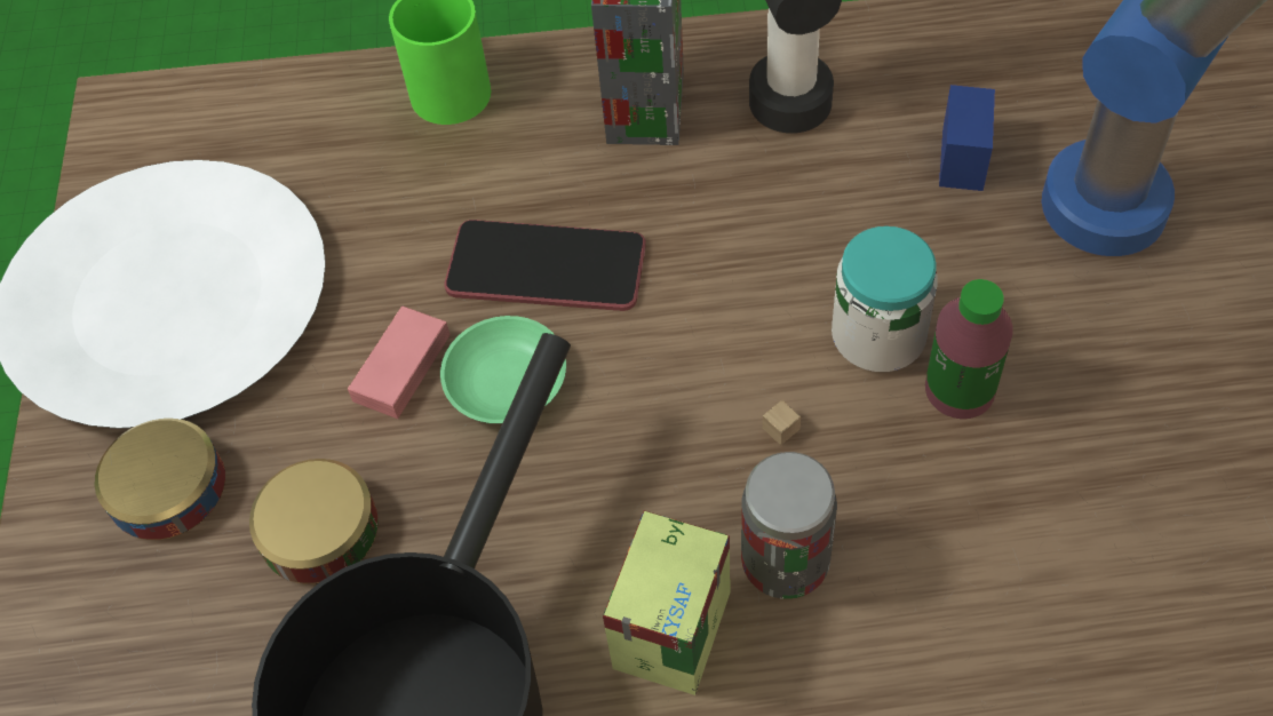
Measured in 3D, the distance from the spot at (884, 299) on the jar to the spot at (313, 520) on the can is 435 mm.
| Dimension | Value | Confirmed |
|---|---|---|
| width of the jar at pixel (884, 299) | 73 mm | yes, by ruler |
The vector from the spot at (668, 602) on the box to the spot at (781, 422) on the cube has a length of 202 mm.
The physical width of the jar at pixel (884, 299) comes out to 73 mm.
